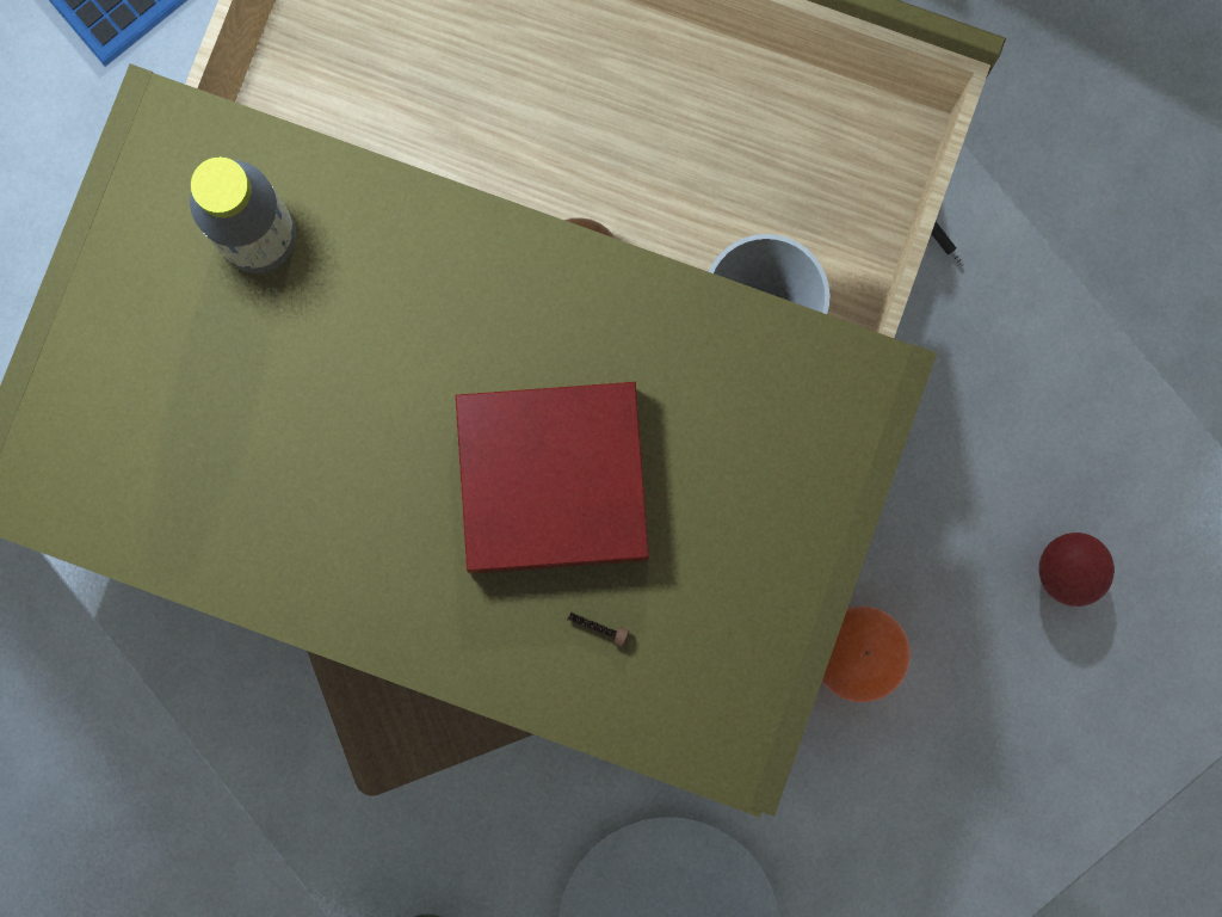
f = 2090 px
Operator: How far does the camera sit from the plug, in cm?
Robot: 164.9 centimeters.
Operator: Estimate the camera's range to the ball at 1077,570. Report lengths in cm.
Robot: 157.2 centimeters.
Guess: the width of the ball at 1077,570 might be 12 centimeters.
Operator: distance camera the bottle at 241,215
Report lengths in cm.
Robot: 113.3 centimeters.
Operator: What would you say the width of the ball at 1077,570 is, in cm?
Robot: 5.6 centimeters.
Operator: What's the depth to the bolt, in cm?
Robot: 120.2 centimeters.
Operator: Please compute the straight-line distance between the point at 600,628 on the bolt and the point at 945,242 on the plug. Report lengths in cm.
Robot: 58.6 centimeters.
